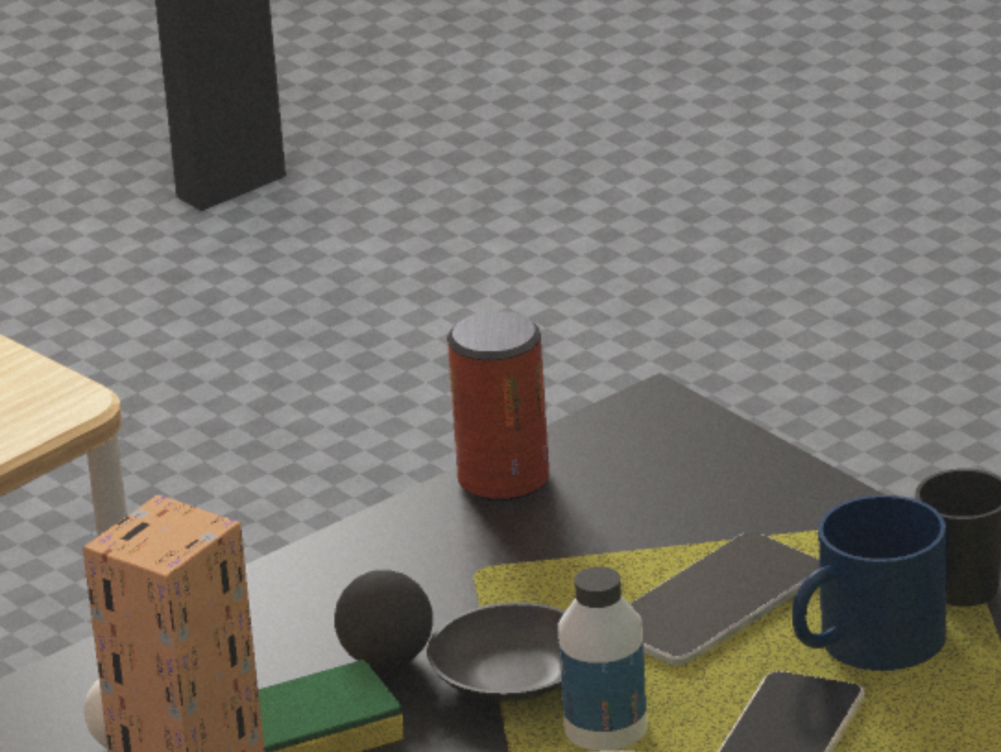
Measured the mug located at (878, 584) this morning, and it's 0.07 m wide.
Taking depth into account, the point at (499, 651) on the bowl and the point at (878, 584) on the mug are 0.19 m apart.
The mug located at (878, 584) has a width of 0.07 m.
